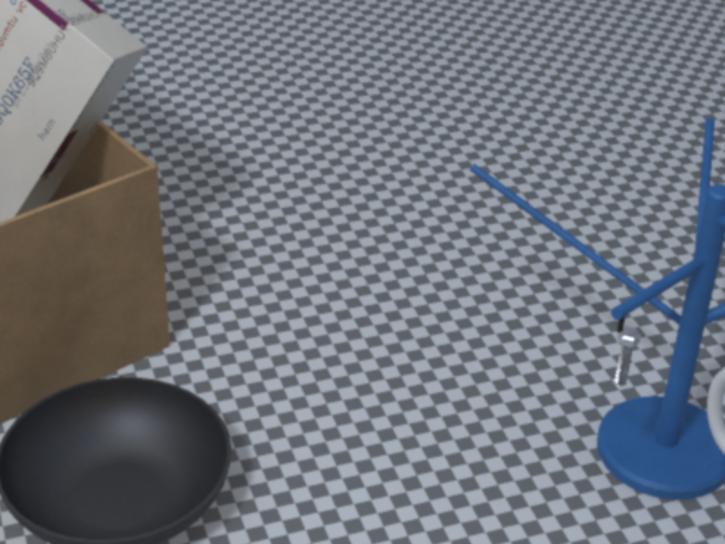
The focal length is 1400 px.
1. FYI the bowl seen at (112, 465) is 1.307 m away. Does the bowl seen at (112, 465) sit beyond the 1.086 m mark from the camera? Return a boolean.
true
